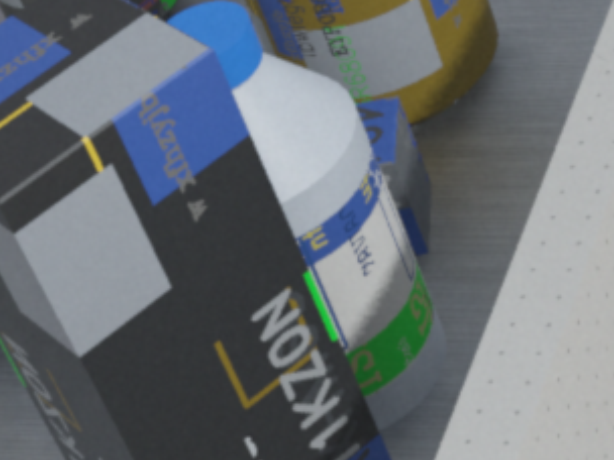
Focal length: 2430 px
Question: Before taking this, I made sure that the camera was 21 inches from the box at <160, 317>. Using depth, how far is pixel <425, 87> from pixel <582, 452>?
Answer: 10.1 inches

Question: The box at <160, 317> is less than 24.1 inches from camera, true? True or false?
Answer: True

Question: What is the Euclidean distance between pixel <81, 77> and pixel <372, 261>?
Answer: 5.2 inches

